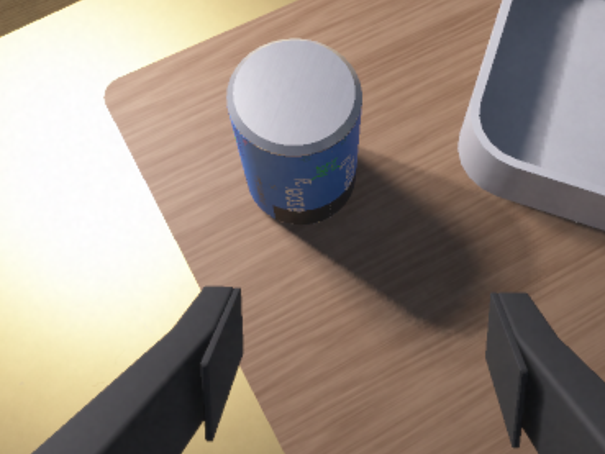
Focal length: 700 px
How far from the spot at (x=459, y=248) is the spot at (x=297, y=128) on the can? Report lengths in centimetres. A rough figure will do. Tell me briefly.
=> Close to 15 cm.
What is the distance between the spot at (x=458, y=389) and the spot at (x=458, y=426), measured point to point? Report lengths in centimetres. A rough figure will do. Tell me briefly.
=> Close to 2 cm.
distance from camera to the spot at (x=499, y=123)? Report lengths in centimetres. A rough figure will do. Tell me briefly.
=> Roughly 49 cm from the viewpoint.
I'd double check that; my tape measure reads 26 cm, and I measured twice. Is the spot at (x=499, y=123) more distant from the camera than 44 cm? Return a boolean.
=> False
